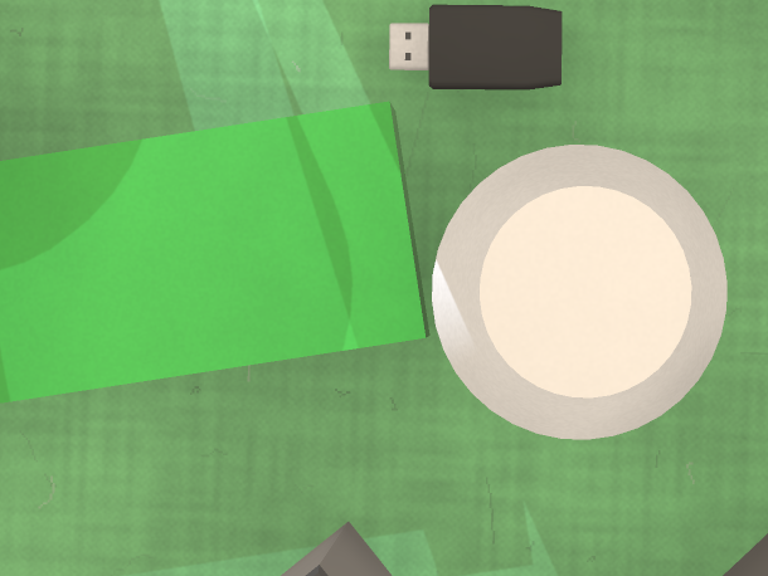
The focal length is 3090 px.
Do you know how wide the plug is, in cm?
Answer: 1.5
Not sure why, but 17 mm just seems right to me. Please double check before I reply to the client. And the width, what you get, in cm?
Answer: 1.5
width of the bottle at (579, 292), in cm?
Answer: 4.4
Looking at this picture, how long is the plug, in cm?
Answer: 3
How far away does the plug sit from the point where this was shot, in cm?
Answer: 54.1
